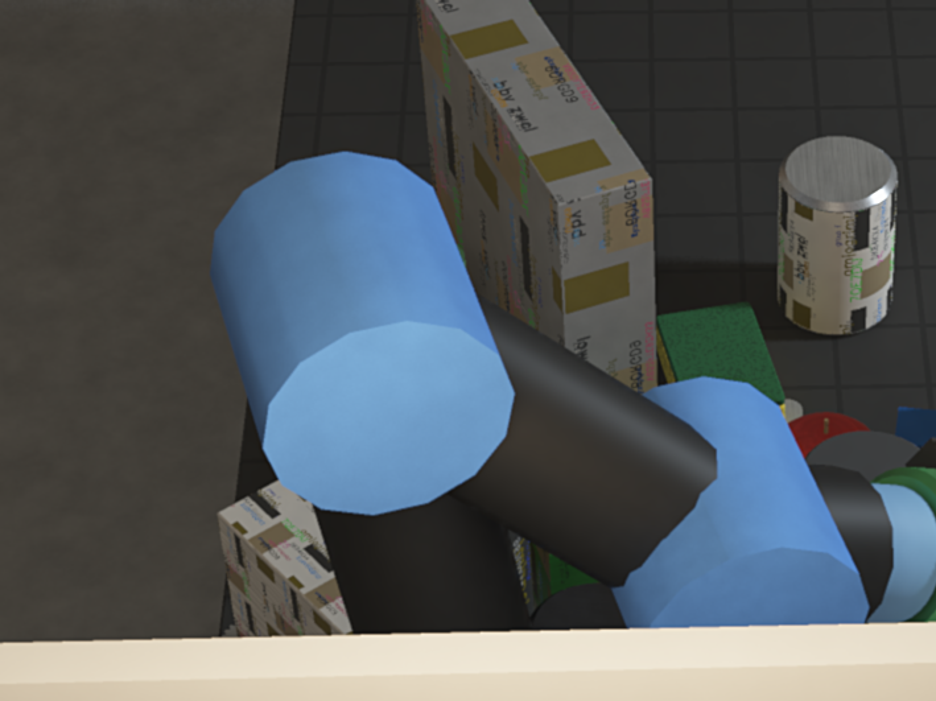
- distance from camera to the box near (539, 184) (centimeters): 171
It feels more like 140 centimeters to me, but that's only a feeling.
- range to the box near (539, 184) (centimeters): 171
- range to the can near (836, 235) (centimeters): 195
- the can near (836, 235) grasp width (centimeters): 7
